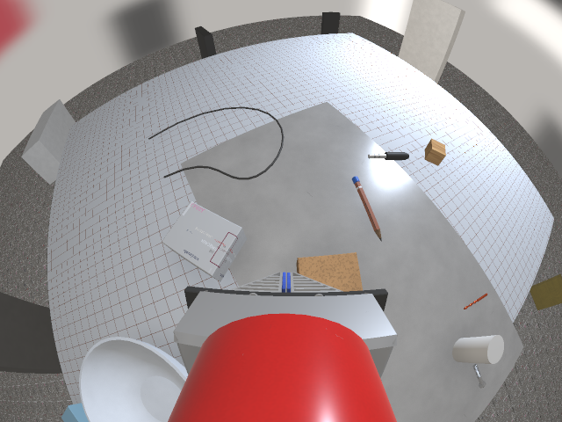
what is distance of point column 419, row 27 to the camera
Close to 143.7 centimetres.
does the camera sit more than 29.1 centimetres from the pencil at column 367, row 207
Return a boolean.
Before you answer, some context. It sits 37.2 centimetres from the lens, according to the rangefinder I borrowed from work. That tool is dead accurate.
true
